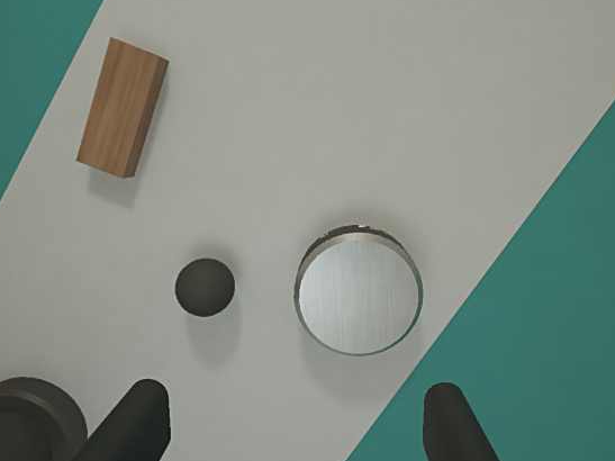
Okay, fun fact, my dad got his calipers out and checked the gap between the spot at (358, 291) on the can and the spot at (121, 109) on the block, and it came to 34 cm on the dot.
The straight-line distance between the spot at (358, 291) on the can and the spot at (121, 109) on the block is 34 cm.
